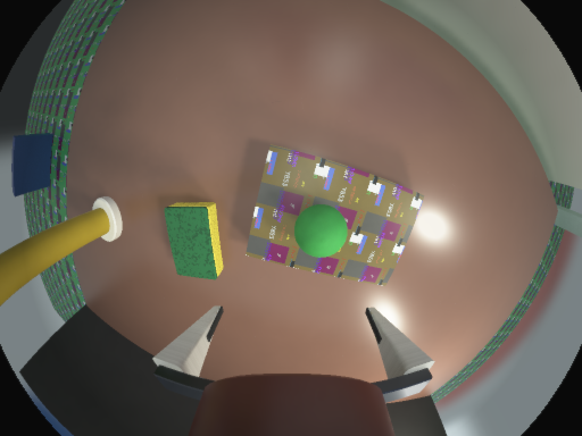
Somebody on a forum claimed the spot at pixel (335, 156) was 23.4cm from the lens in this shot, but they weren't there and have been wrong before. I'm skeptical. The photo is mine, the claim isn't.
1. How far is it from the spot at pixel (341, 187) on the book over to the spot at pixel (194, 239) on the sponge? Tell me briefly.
Around 20cm.
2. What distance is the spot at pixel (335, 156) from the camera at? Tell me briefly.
Somewhere near 24.2cm.
